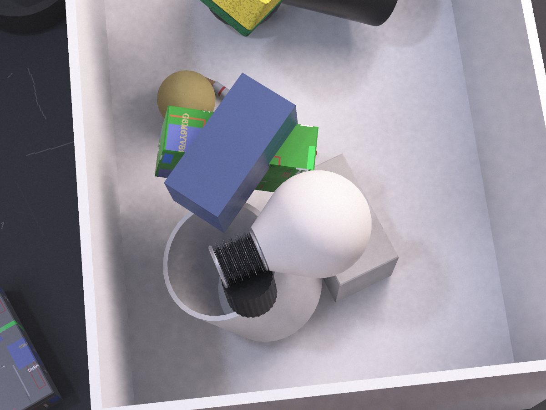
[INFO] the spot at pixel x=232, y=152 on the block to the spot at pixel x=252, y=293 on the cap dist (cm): 7.8
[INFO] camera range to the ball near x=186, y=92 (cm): 76.9
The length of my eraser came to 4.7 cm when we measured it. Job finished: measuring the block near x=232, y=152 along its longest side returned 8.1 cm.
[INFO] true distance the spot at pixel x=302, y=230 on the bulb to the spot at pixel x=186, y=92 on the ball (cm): 19.9
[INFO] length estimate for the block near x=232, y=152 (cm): 8.1
